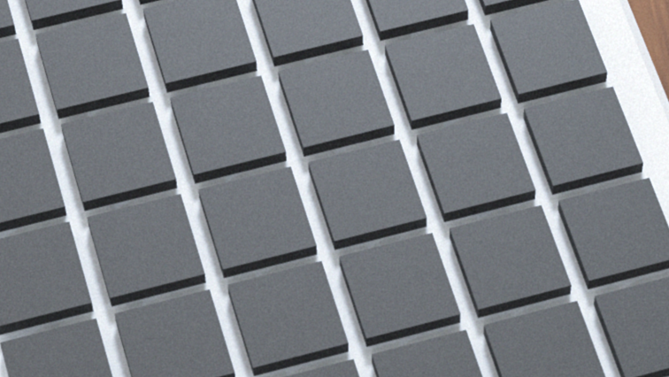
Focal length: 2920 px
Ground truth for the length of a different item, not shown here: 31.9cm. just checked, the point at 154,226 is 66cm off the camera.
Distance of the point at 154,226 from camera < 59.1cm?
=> Nope.
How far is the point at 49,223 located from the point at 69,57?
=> 4.3cm.
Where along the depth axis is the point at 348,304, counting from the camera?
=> 65.3cm.
